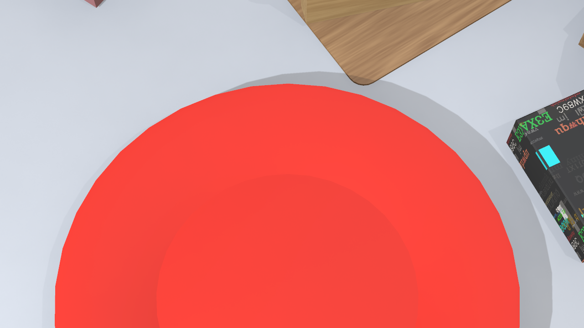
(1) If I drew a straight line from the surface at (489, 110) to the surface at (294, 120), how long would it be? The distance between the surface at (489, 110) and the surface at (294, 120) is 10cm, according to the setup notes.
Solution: 10cm
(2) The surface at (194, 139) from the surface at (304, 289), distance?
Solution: About 9.2cm
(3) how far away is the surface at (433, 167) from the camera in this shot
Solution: About 49.3cm
